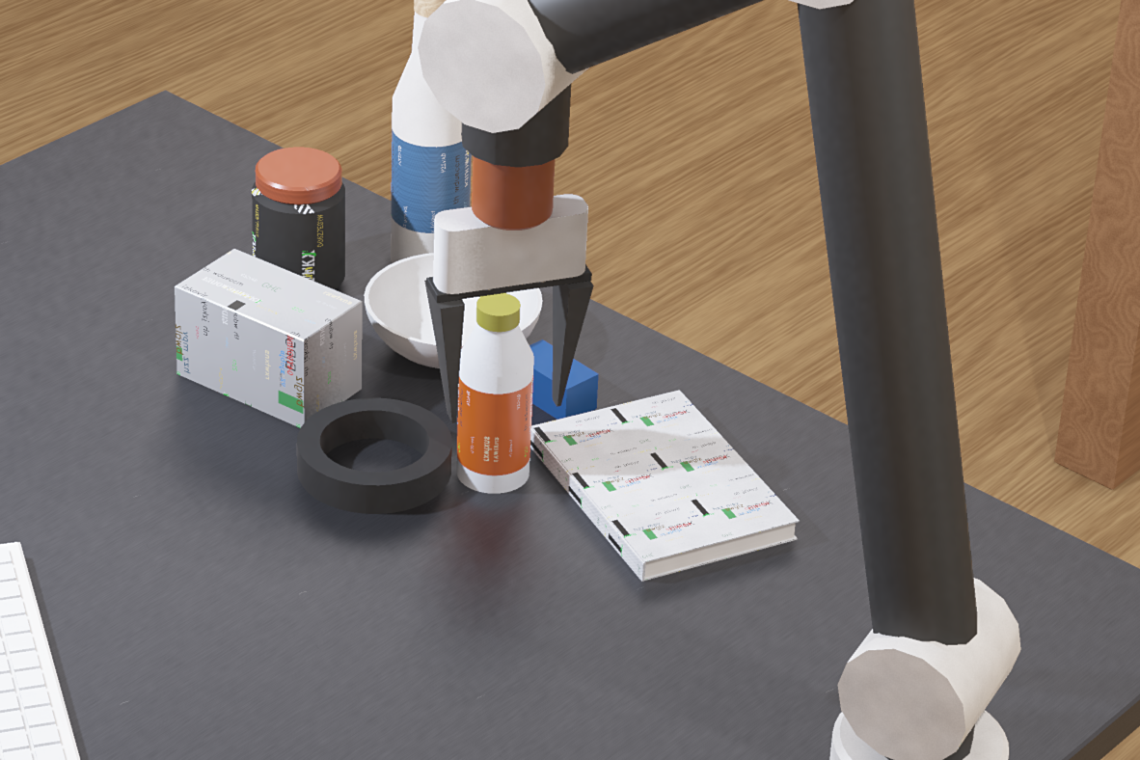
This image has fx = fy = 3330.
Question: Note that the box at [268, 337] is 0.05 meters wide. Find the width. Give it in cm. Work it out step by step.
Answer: Physical span ≈ 5.0 cm, as given
So the width is 5.0 cm.
